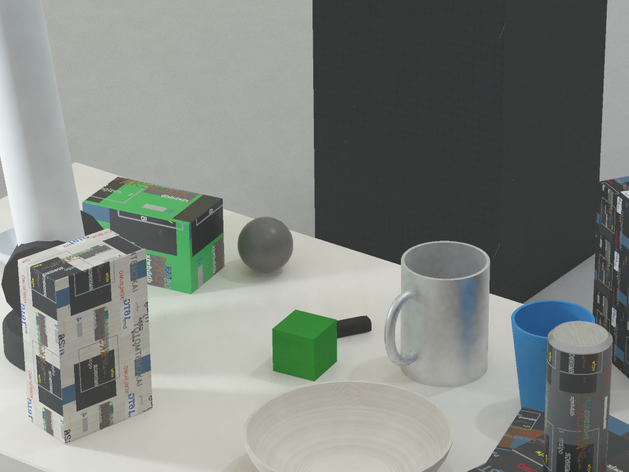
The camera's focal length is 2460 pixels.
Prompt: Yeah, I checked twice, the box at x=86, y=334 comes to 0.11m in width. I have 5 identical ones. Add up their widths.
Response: That would be 0.55m.

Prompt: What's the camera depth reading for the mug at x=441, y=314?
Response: 2.23m from the camera.

